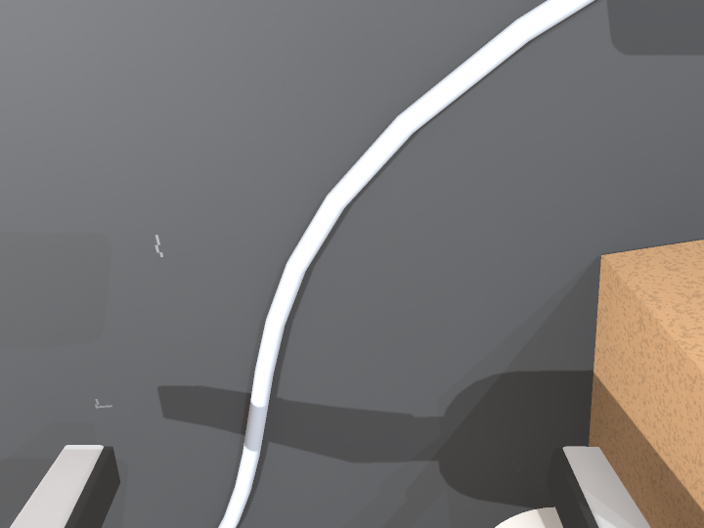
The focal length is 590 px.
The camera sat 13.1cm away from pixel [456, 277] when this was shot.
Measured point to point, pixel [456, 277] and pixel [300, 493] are 7.7cm apart.
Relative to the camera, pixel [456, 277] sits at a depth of 13.1cm.
